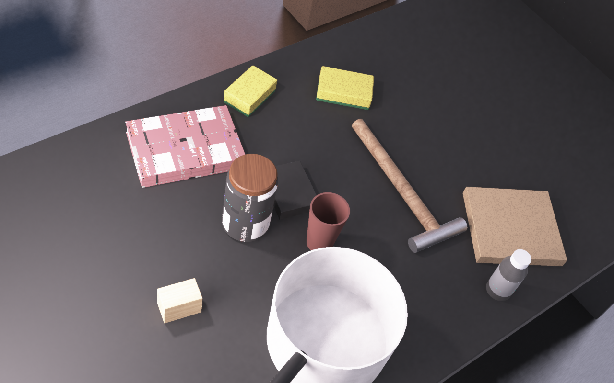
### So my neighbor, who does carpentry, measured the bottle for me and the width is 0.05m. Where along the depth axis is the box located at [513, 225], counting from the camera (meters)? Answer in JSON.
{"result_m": 1.57}

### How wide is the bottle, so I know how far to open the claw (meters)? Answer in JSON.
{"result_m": 0.05}

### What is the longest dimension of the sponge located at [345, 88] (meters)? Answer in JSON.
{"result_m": 0.12}

